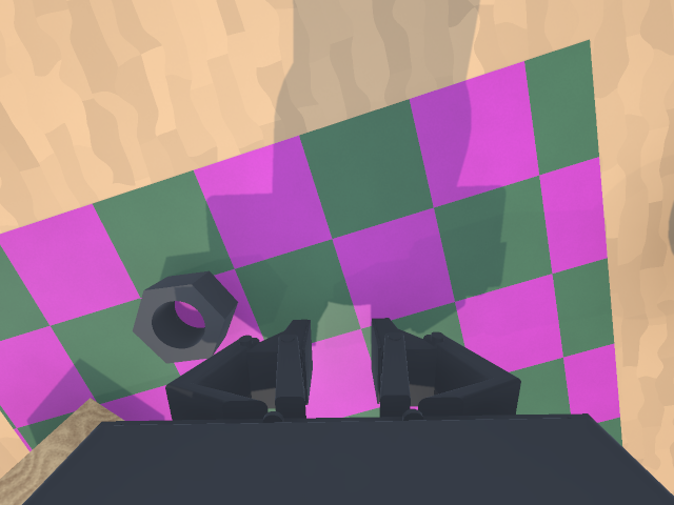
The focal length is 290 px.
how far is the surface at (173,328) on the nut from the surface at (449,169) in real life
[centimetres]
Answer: approx. 13.4 cm
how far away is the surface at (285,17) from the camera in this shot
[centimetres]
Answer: approx. 10.4 cm
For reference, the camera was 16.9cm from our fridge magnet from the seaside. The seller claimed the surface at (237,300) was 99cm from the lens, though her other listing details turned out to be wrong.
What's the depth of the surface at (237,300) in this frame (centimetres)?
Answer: approx. 13 cm
